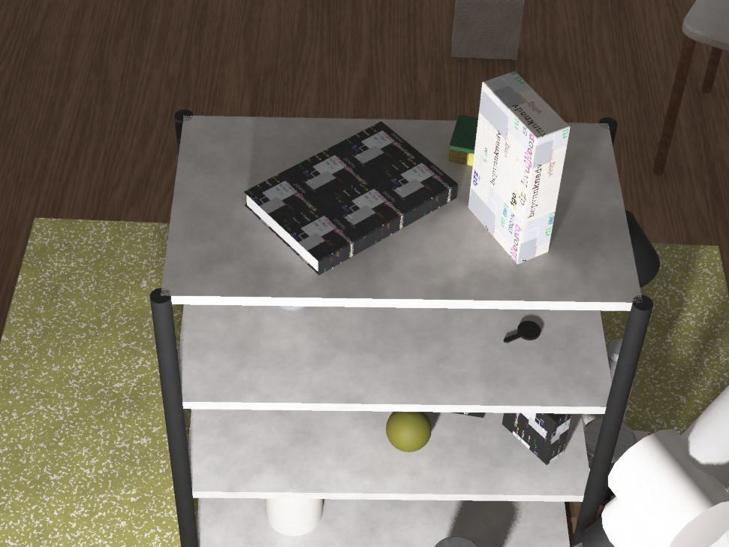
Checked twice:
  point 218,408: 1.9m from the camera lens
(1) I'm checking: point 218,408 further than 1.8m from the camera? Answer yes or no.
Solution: yes
